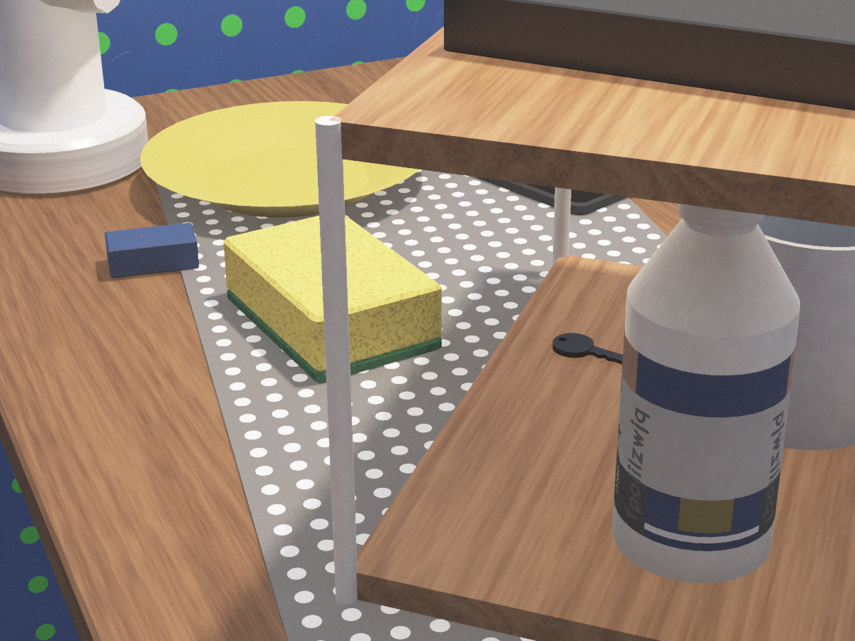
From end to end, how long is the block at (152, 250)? 2 inches.
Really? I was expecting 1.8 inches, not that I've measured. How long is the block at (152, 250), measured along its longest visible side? 2 inches.
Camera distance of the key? 28.8 inches.
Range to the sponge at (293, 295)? 29.1 inches.
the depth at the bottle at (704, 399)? 21.1 inches.
